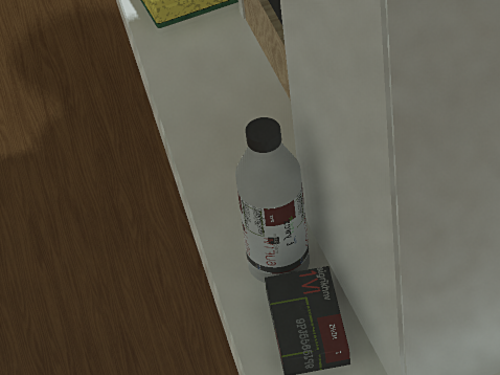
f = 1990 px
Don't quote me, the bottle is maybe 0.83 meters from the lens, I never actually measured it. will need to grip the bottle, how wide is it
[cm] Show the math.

Distance ≈ 172.8 cm
Opposite edges: (240, 202), (302, 194)
Size in pixels = √((302 − 240)² + (202 − 194)²) = 63 px
Physical size = distance × size in pixels / focal length = 172.8 × 63 / 1990 = 5.5 cm
